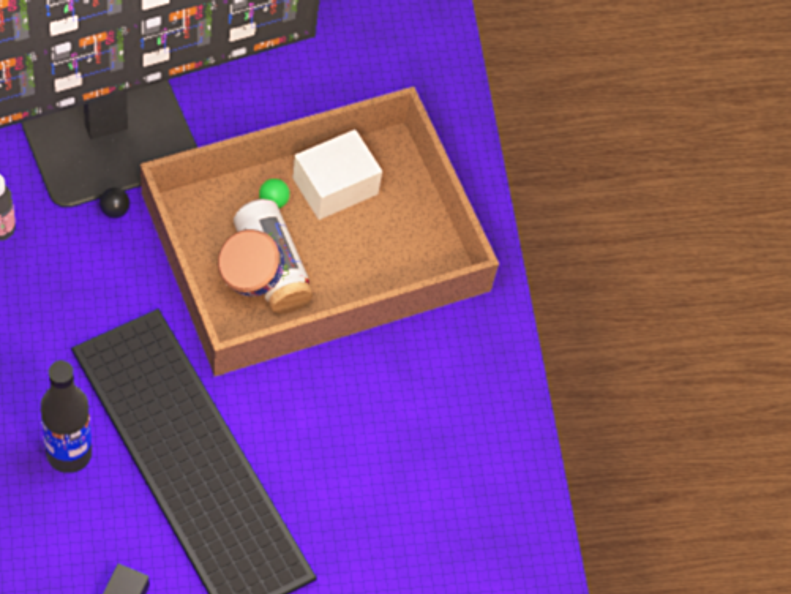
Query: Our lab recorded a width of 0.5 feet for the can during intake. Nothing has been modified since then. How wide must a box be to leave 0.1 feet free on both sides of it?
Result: 0.7 feet.
